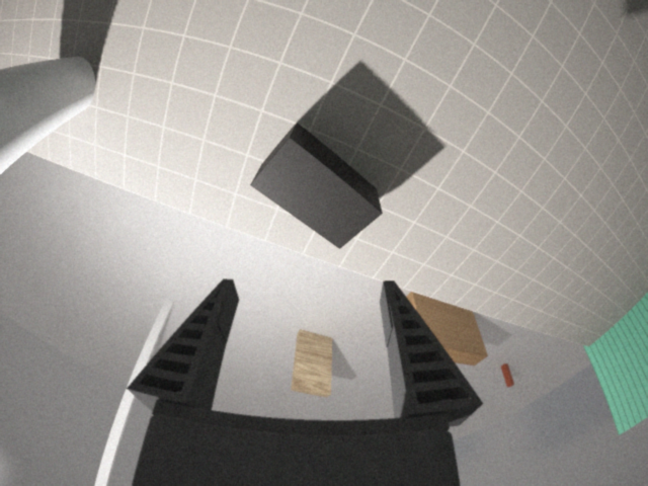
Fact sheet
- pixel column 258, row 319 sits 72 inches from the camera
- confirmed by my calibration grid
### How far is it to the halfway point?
36 inches.

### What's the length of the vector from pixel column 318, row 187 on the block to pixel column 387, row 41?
Roughly 4.4 inches.

